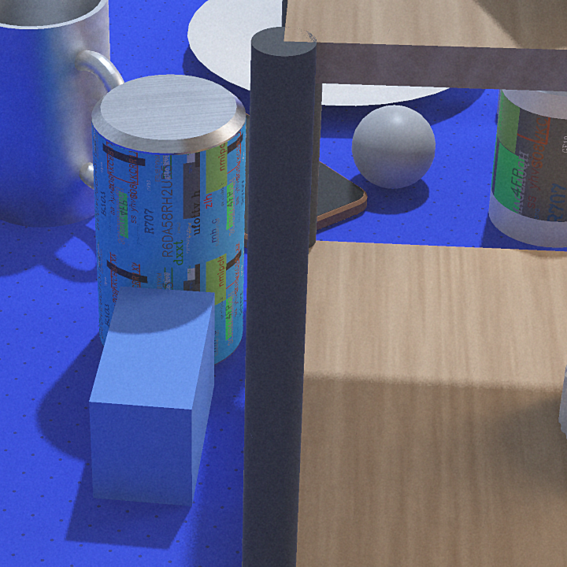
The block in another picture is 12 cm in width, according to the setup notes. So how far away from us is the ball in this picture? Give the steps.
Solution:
Real size ≈ 4.2 cm
Edges: (352, 147), (435, 147)
Size in the image = 435 − 352 = 83 px
Focal length ≈ 1830 px
Distance = focal length × real size ÷ size in the image = 1830 × 4.2 ÷ 83 = 92.6 cm
